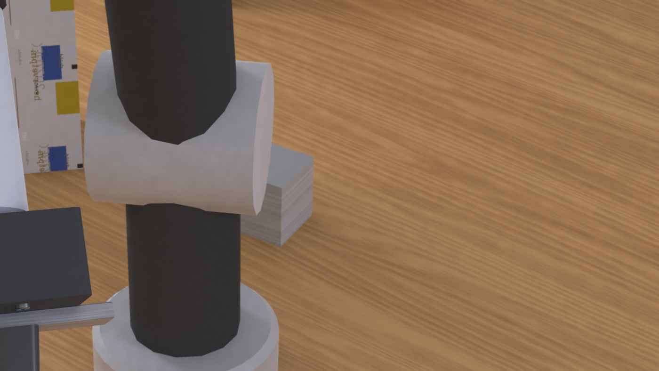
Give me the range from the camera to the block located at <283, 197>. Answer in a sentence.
The camera sees the block located at <283, 197> at a depth of 107.4 centimeters.
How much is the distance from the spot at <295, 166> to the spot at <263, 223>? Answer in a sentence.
The Euclidean distance from the spot at <295, 166> to the spot at <263, 223> measures 3.8 centimeters.
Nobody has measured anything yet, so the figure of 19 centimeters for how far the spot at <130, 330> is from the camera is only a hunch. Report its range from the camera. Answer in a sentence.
Along the camera's viewing axis, the spot at <130, 330> is 96.8 centimeters out.
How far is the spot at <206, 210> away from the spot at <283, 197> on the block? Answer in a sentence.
Going straight from the spot at <283, 197> on the block to the spot at <206, 210> covers 17.4 centimeters.
